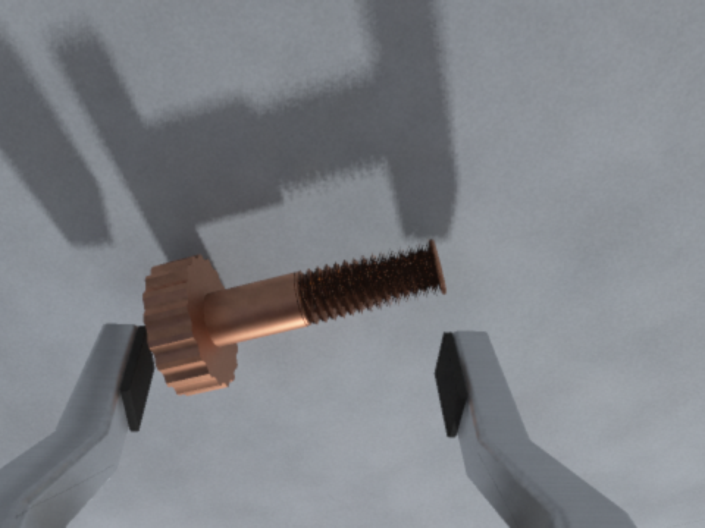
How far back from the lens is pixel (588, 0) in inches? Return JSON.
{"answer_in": 4.5}

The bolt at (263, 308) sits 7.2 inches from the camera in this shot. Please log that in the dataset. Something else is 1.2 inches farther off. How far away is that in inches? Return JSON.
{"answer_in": 8.4}

